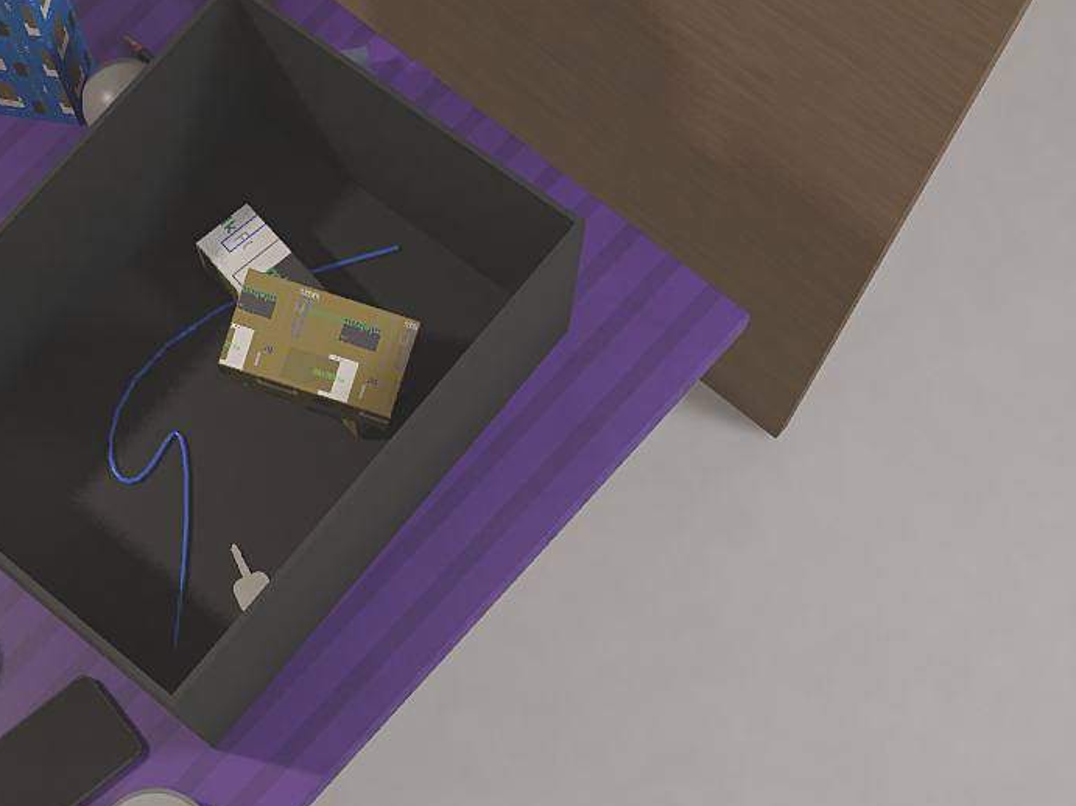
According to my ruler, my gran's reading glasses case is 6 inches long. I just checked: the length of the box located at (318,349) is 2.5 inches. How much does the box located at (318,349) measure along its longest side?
2.5 inches
